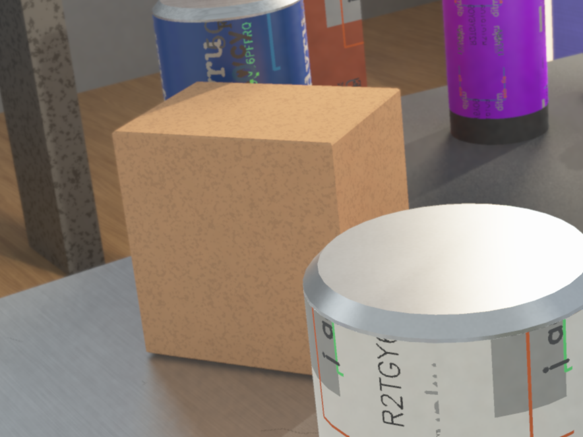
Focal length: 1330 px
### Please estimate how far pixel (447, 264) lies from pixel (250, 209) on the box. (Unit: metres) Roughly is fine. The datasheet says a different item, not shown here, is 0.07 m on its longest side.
0.17 m

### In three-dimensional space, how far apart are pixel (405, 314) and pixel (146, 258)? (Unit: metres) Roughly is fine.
0.23 m

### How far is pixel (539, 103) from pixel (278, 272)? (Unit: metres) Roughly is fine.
0.28 m

